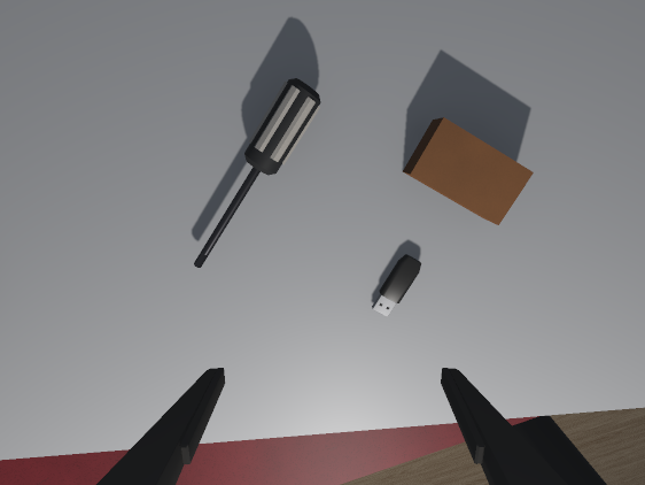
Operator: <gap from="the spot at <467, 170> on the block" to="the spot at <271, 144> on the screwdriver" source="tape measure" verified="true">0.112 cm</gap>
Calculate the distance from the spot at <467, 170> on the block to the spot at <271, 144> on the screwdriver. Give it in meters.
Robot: About 0.112 m, going by the photo. Is 0.112 cm a typo?
